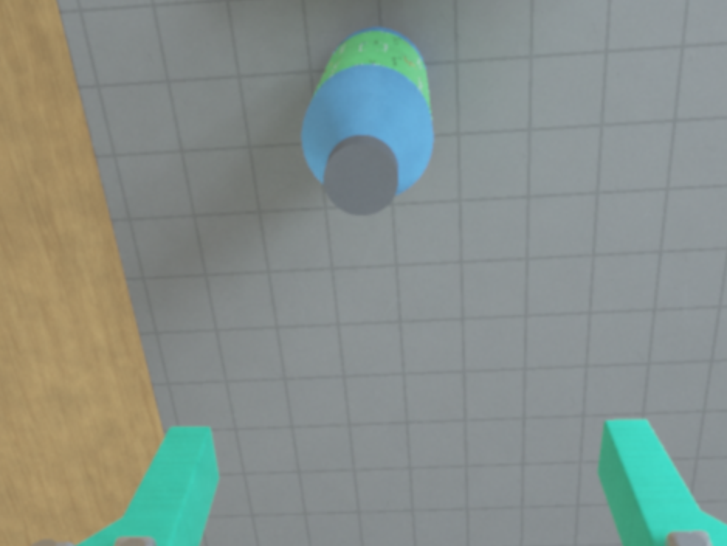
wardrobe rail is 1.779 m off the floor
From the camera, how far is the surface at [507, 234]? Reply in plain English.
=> 0.518 m or so.
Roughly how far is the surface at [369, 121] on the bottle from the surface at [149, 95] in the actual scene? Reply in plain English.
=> Around 0.219 m.
